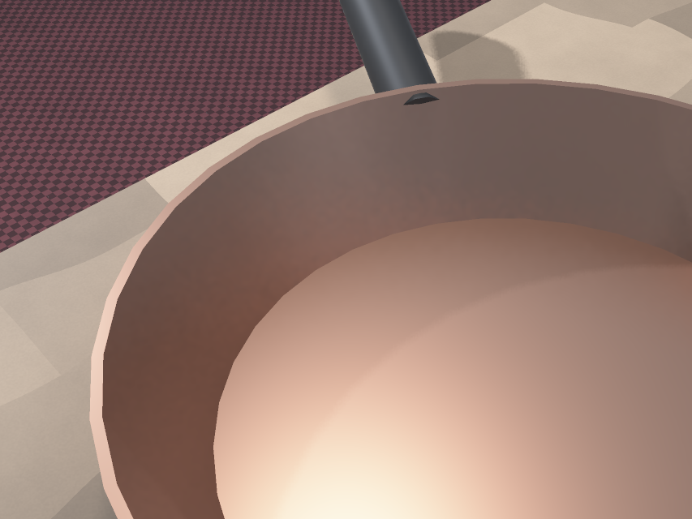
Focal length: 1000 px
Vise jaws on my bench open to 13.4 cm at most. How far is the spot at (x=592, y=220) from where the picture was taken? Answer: About 35.2 cm.
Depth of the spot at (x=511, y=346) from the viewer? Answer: About 31.1 cm.
